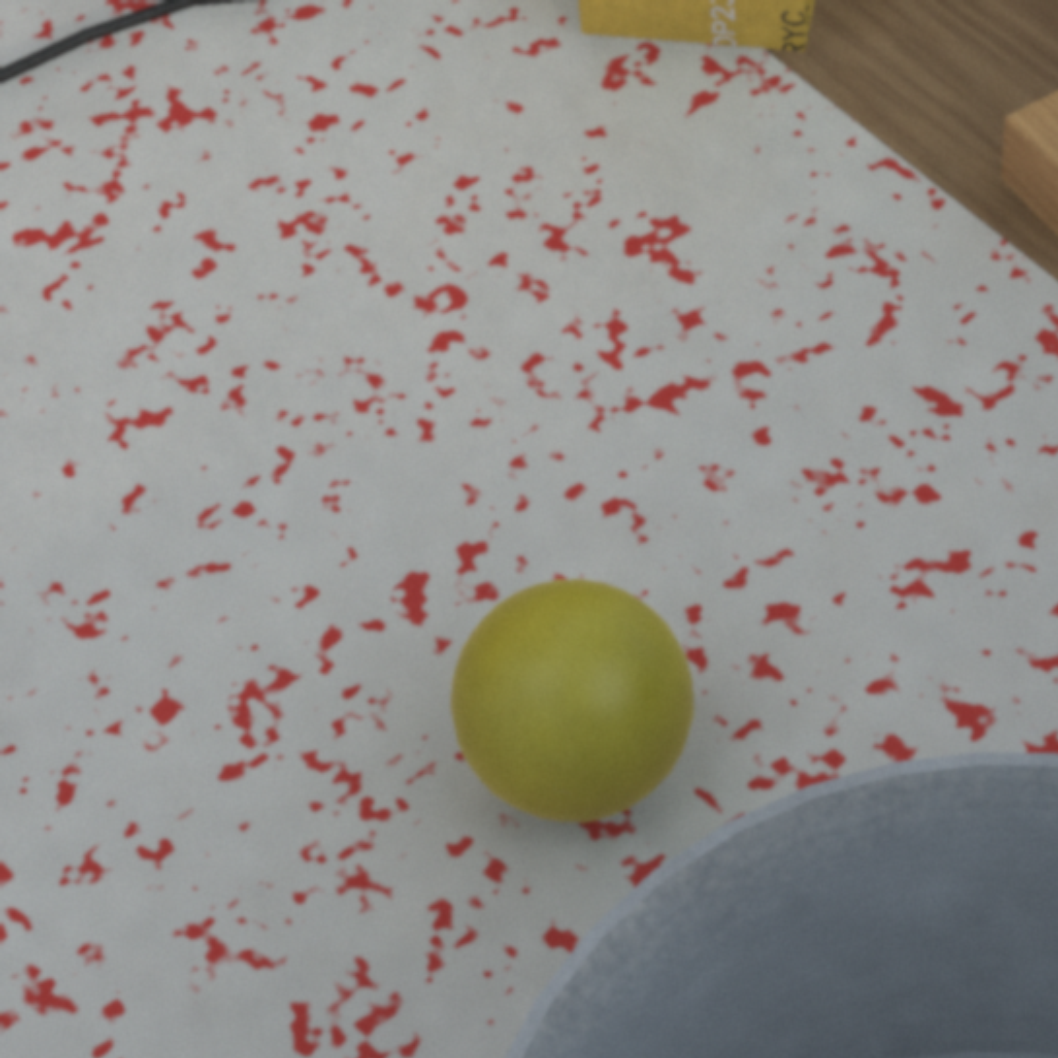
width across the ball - 5.5 cm
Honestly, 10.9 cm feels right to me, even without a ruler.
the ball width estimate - 5.5 cm
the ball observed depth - 66.5 cm
